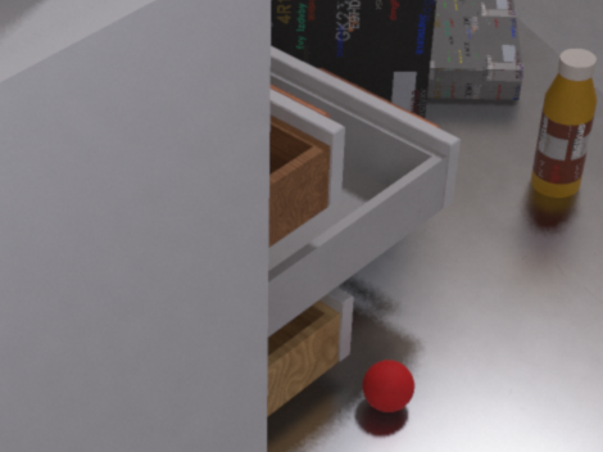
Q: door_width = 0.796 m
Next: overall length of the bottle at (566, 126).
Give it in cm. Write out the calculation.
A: Depth ≈ 122.9 cm
Edge pixels: (552, 197), (579, 49)
Size in the image = sqrt((579 - 552)^2 + (197 - 49)^2) = 150 px
Focal length ≈ 1400 px
Actual size = depth * size in the image / focal length = 122.9 * 150 / 1400 = 13.2 cm
